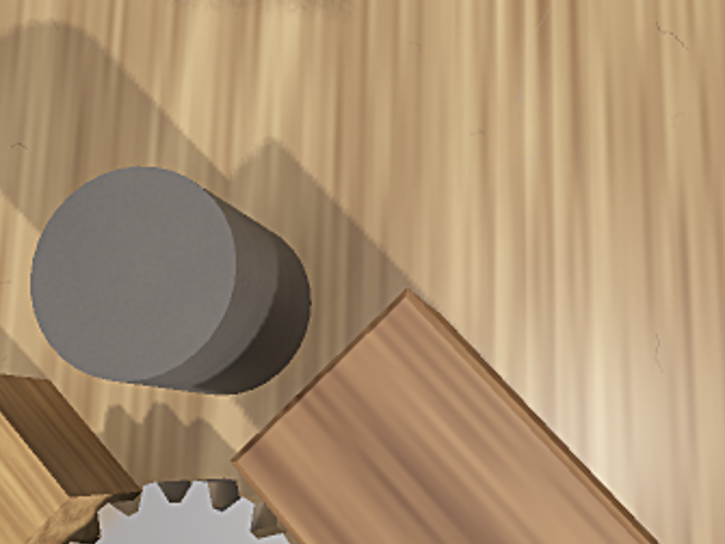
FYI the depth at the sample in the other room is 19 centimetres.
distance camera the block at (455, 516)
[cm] 19.4 cm
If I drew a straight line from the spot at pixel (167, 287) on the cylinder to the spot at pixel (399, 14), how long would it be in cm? 9.3 cm
